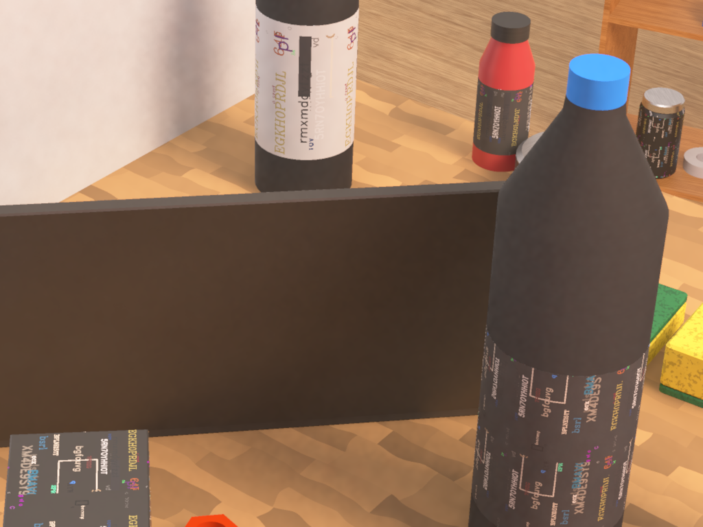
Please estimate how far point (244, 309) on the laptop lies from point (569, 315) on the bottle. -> 0.213 meters.
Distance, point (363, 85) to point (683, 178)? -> 1.418 meters.
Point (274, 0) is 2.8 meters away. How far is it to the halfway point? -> 1.4 meters.
